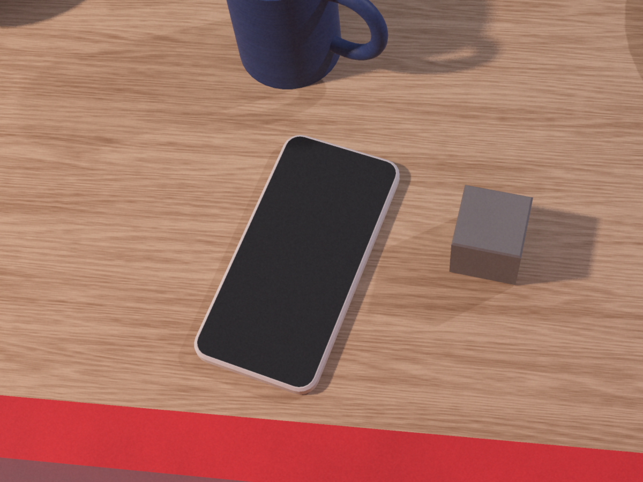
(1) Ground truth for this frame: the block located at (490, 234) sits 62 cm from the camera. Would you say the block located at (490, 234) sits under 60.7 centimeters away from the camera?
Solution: No
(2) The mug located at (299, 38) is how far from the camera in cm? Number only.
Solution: 67.3
